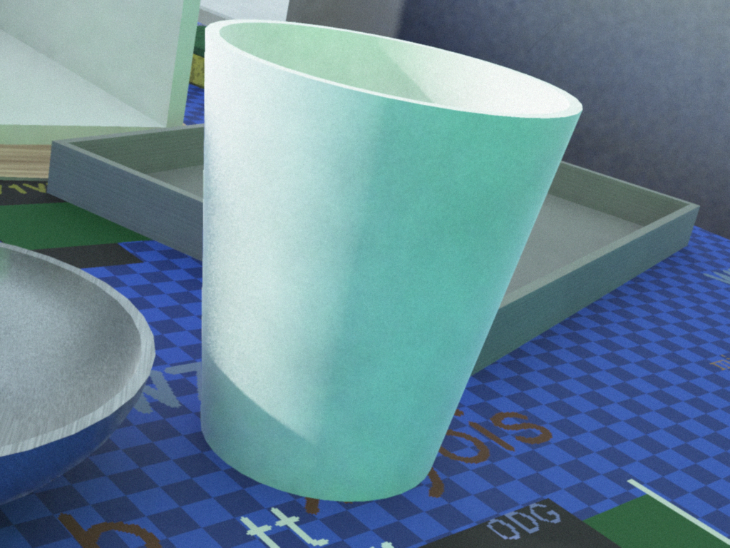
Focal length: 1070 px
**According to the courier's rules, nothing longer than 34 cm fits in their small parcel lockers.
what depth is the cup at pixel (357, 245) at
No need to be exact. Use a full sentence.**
Seen from the camera, the cup at pixel (357, 245) lies at a depth of 22 cm.

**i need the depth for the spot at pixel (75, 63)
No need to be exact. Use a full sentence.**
The camera is separated from the spot at pixel (75, 63) by 58 cm.

